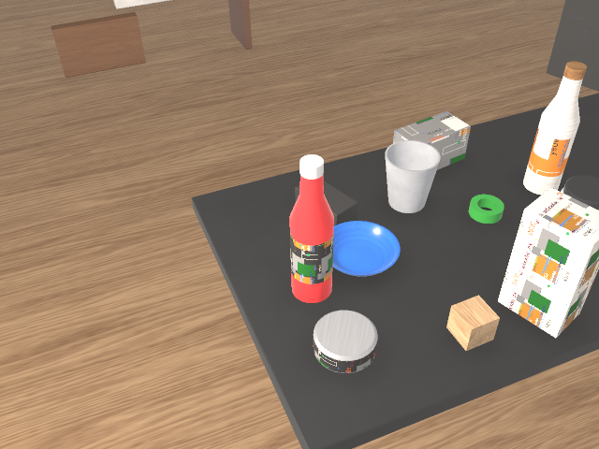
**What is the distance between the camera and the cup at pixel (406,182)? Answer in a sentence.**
Along the camera's viewing axis, the cup at pixel (406,182) is 1.007 meters out.

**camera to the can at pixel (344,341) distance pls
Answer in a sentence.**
The can at pixel (344,341) sits 0.811 meters from the camera.

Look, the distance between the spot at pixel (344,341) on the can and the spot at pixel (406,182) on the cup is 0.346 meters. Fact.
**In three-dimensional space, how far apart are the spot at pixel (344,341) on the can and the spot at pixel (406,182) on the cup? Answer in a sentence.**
Taking depth into account, the spot at pixel (344,341) on the can and the spot at pixel (406,182) on the cup are 0.346 meters apart.

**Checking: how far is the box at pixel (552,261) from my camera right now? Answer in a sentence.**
The distance from the camera to the box at pixel (552,261) is 0.873 meters.

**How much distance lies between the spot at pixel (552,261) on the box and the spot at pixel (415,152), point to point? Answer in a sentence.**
The spot at pixel (552,261) on the box and the spot at pixel (415,152) are 0.37 meters apart.

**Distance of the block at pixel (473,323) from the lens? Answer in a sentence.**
The camera sees the block at pixel (473,323) at a depth of 0.897 meters.

